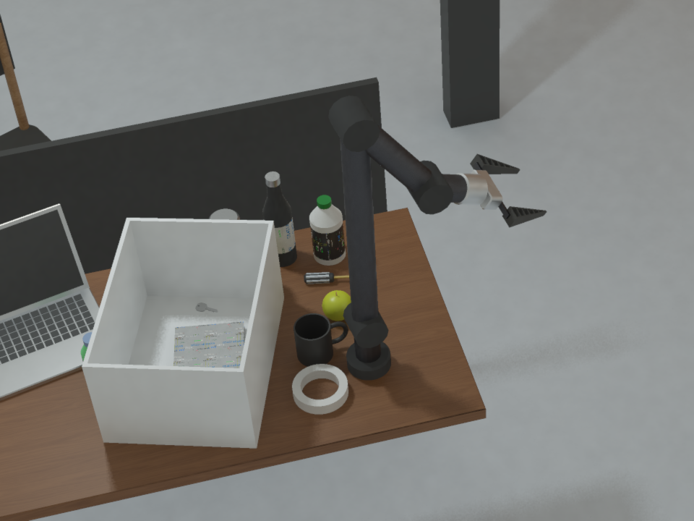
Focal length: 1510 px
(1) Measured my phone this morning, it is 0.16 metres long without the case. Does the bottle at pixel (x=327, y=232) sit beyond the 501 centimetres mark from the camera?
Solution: no
